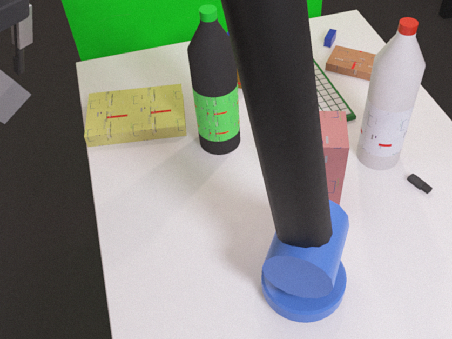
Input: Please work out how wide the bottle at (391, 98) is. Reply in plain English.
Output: The bottle at (391, 98) has a width of 0.086 meters.
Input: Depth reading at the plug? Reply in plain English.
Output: Along the camera's viewing axis, the plug is 0.984 meters out.
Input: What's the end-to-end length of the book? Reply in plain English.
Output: The overall length of the book works out to 0.211 meters.
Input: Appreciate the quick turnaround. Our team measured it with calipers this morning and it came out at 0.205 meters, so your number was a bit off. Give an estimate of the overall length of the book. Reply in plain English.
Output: The true length of the book, not its pixel size, is 0.205 meters.
